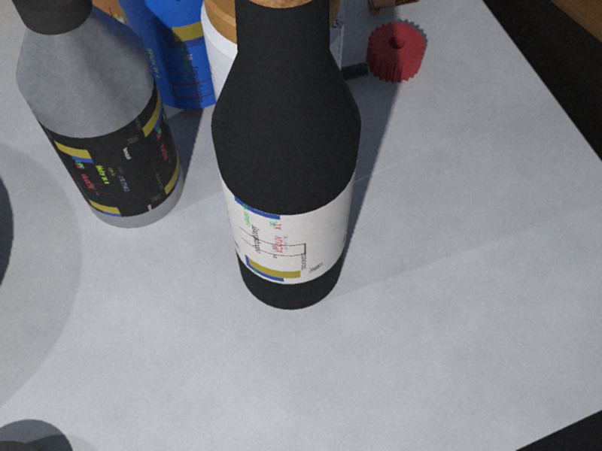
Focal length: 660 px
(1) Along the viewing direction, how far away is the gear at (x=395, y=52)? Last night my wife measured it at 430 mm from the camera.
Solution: 430 mm
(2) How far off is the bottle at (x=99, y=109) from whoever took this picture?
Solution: 294 mm
